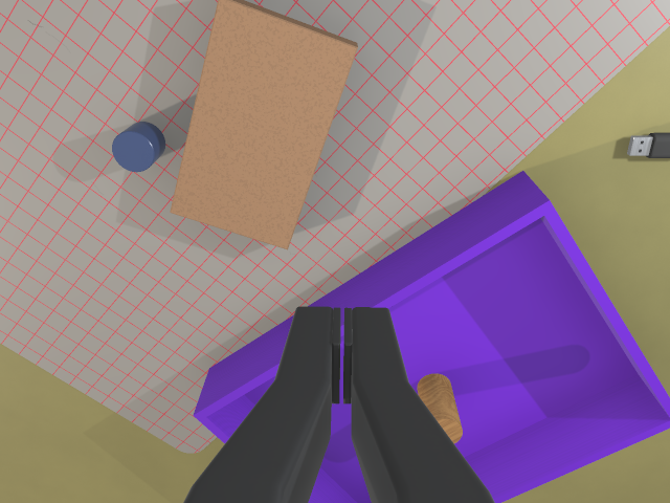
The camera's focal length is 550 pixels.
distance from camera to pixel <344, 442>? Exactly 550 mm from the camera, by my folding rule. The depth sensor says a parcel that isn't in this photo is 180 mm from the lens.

That's 550 mm.

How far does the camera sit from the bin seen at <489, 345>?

That's 492 mm.

